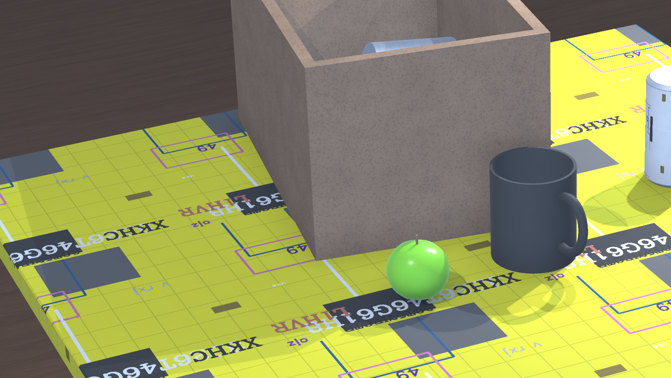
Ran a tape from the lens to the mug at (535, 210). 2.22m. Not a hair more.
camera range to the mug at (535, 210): 2.22m
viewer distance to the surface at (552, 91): 2.66m
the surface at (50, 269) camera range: 2.31m
